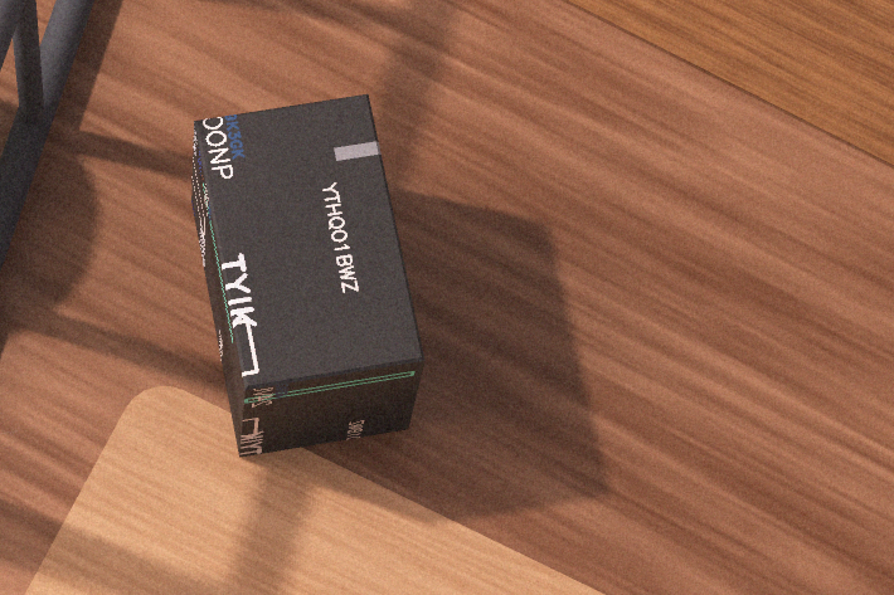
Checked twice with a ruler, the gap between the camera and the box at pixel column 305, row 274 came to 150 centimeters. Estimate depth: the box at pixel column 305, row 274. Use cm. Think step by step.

Depth = 150.0 cm (as stated)
Answer: 150.0 cm
